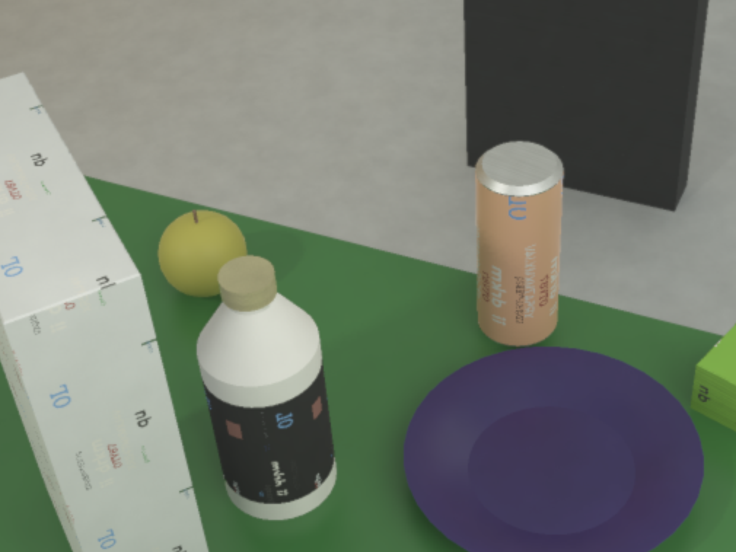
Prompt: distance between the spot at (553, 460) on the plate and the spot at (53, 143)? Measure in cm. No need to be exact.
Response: About 36 centimeters.

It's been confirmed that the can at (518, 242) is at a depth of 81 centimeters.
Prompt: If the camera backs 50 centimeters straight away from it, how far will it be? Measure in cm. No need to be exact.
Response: 131 centimeters.

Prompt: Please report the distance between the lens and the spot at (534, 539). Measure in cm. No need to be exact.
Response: About 75 centimeters.

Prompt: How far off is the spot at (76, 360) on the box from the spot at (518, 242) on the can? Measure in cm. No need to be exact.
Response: About 35 centimeters.

